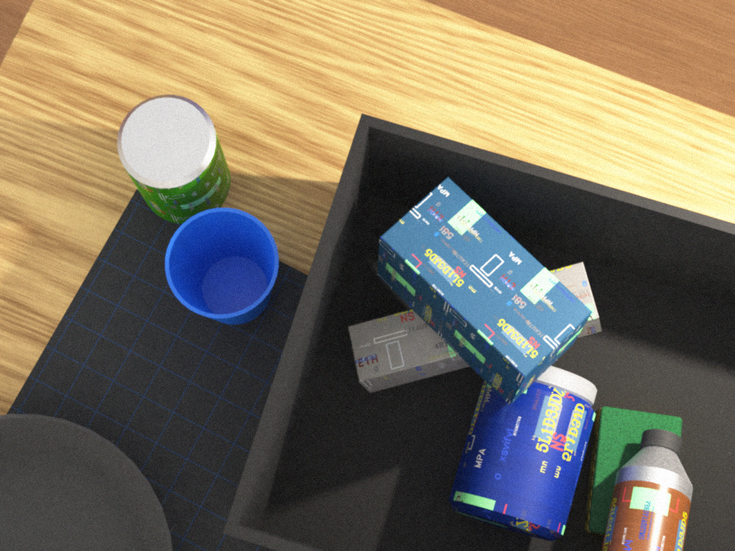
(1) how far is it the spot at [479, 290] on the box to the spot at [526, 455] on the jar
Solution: 13.4 centimeters
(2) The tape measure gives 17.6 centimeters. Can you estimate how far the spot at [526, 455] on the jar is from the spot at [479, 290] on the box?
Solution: 17.6 centimeters
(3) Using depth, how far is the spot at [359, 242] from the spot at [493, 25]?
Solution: 120 centimeters
